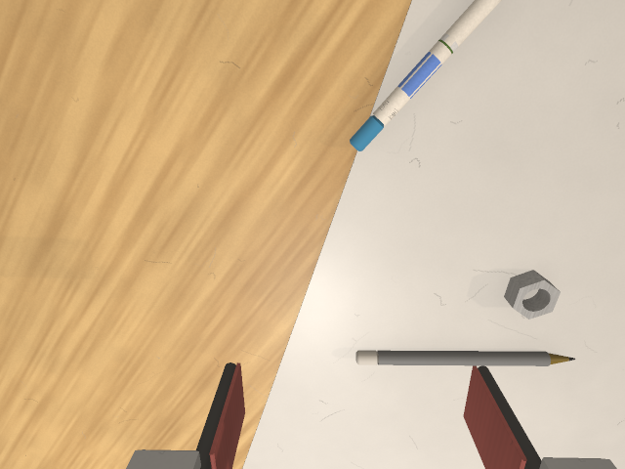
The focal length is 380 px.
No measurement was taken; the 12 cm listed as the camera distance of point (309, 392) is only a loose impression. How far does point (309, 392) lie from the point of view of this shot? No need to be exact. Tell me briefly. Depth: 22 cm.
